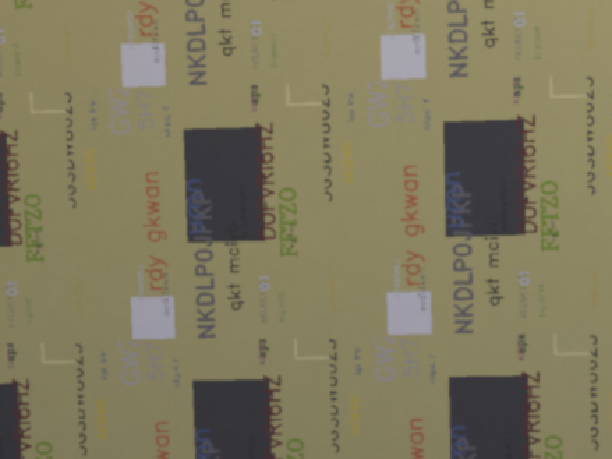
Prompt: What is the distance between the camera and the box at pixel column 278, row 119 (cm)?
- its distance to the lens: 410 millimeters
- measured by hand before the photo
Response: 41

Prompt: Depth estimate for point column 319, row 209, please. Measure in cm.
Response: 41.3

